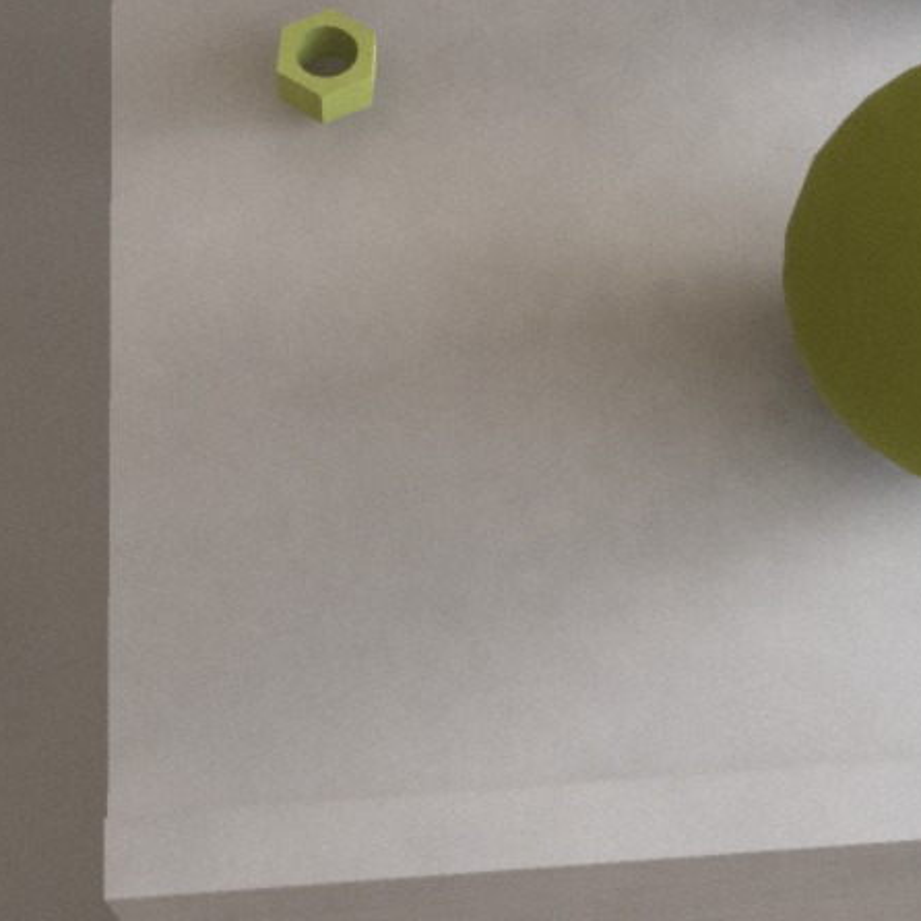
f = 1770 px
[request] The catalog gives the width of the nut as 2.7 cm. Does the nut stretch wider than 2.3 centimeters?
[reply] yes
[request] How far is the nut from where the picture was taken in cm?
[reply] 50.6
